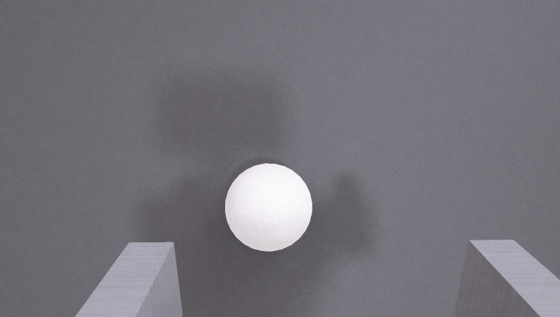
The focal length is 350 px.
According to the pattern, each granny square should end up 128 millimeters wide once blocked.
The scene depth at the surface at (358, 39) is 213 millimeters.
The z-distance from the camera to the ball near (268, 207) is 153 millimeters.
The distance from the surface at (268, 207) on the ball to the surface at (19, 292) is 147 millimeters.
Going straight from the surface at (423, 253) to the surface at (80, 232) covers 188 millimeters.
